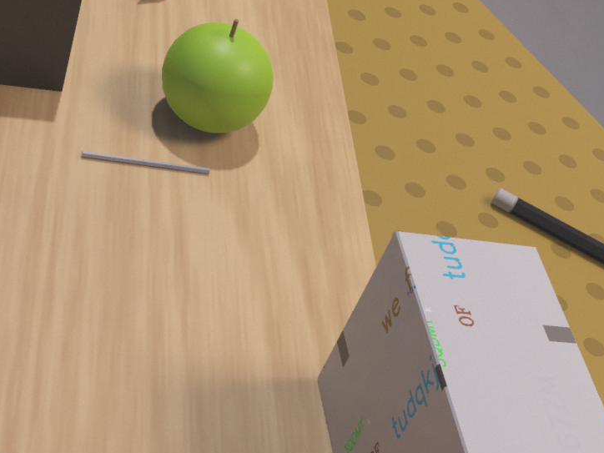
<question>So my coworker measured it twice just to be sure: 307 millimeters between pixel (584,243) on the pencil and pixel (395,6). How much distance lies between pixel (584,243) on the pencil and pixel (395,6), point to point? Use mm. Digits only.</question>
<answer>307</answer>
